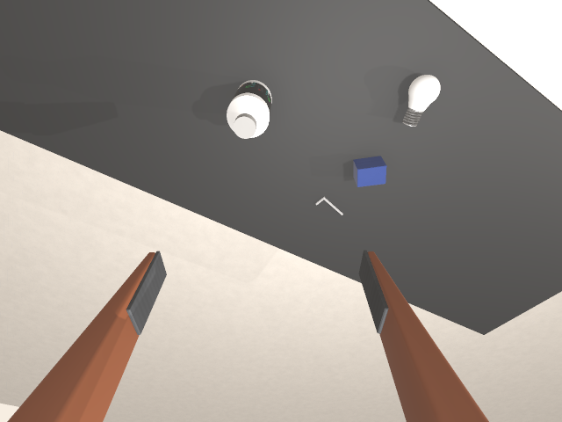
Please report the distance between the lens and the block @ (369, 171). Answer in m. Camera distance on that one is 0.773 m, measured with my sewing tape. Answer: 0.773 m
